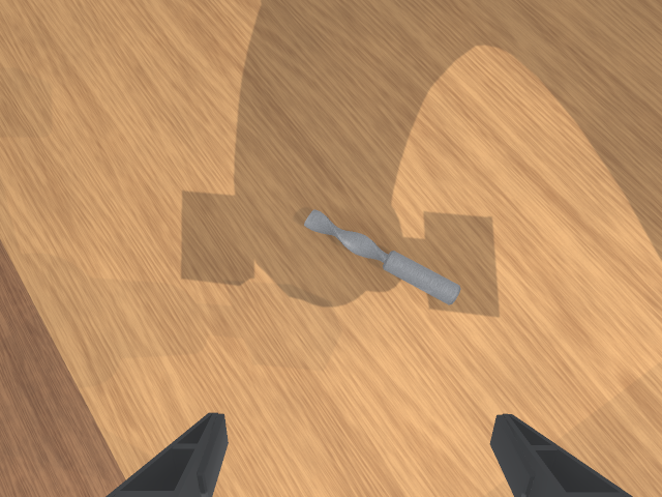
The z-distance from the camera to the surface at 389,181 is 8 in.
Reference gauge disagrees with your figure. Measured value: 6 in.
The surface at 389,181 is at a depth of 6 in.
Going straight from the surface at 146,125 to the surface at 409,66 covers 5 in.
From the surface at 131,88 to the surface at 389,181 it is 5 in.
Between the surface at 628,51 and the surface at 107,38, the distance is 9 in.
